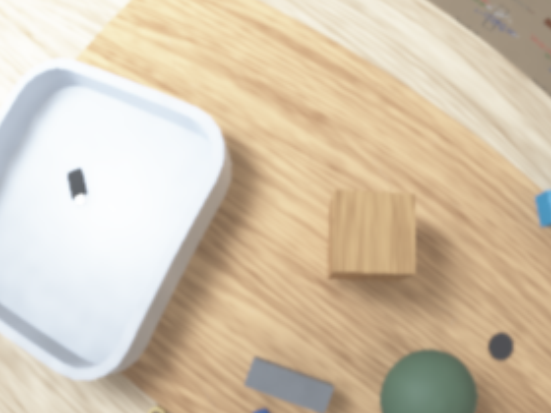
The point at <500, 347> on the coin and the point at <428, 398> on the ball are 10.3 centimetres apart.
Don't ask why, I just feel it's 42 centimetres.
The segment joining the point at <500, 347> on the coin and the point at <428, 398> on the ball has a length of 10.3 centimetres.
